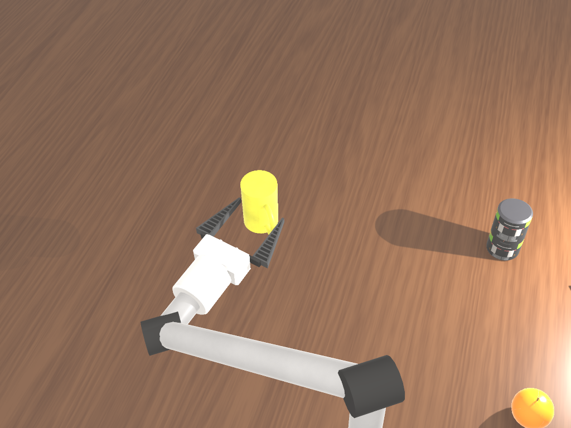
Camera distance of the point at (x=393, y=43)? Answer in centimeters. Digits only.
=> 187.1
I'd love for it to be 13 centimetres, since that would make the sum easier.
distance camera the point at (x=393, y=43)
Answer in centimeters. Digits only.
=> 187.1
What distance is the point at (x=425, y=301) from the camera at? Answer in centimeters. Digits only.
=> 130.6
